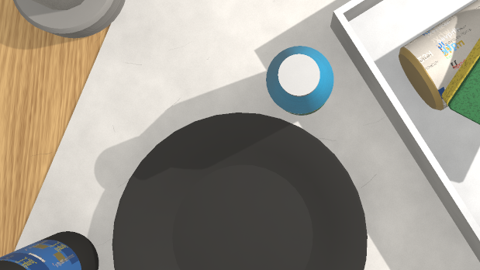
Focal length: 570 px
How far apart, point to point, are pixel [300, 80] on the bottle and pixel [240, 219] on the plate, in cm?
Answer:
Around 18.7 centimeters.
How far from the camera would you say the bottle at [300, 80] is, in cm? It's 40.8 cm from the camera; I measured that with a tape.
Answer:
40.8 centimeters.
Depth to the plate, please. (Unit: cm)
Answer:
Around 52.9 centimeters.
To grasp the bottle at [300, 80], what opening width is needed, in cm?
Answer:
Around 5.2 centimeters.
